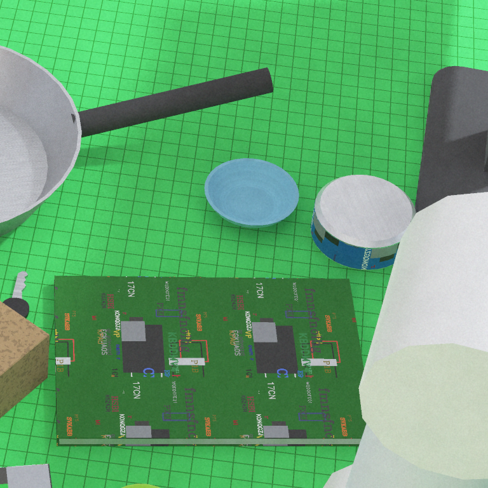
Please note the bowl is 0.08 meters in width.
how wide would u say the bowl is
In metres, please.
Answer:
0.08 meters.
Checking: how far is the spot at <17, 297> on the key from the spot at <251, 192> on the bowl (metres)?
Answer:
0.24 meters.
